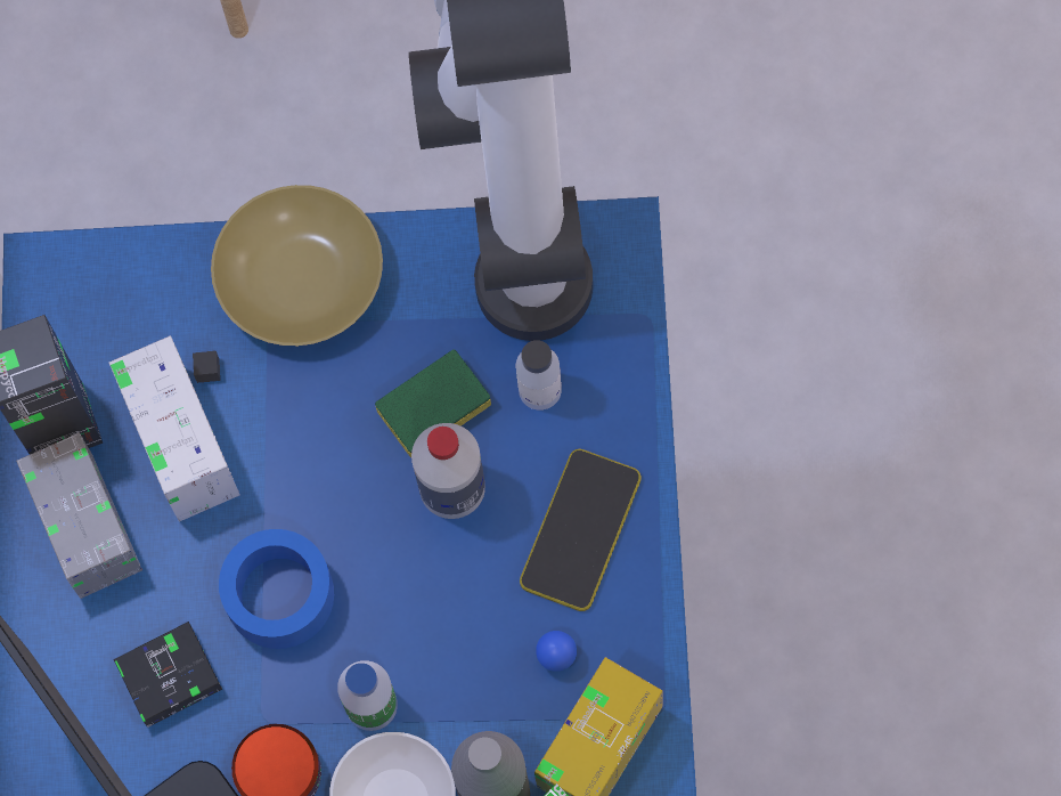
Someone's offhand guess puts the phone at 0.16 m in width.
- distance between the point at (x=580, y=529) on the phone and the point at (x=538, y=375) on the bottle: 0.16 m.
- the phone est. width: 0.08 m.
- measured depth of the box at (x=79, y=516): 2.85 m.
